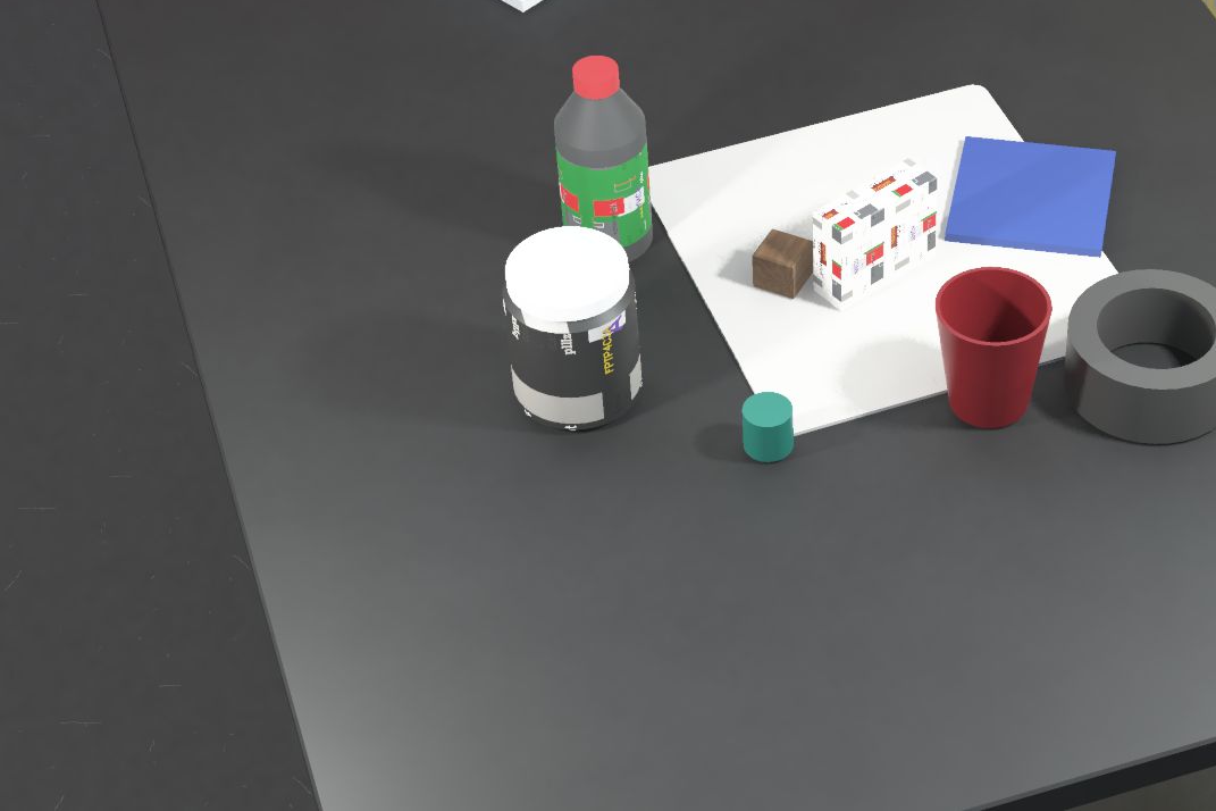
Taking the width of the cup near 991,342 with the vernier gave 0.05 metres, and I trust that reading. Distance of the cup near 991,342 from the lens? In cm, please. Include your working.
True size: about 5.0 cm (as stated)
Endpoints: (939, 333), (1039, 359)
Size in pixels = sqrt((1039 - 939)^2 + (359 - 333)^2) = 103 px
Focal length: about 2760 px
Depth = focal length * true size / size in pixels = 2760 * 5.0 / 103 = 134.0 cm
